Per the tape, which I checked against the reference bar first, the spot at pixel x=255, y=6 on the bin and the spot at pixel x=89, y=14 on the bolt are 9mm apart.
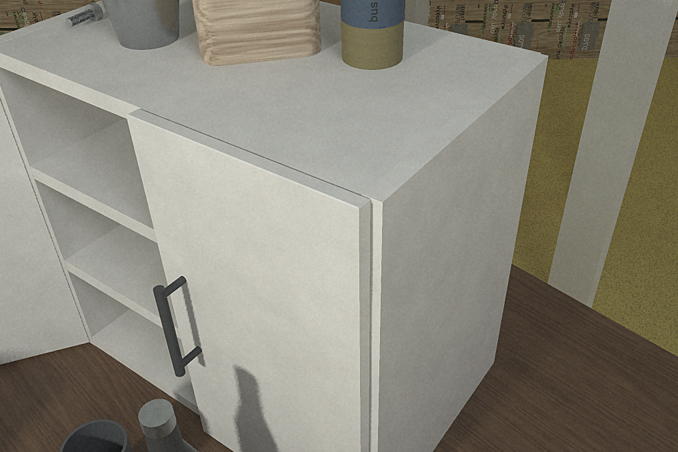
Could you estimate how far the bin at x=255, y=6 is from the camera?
About 614mm
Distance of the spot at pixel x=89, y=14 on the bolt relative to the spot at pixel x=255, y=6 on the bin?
It looks closer to 230mm, so I'd double-check that 9mm.
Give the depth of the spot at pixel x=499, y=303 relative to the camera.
About 826mm
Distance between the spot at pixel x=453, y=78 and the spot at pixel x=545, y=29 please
About 2731mm
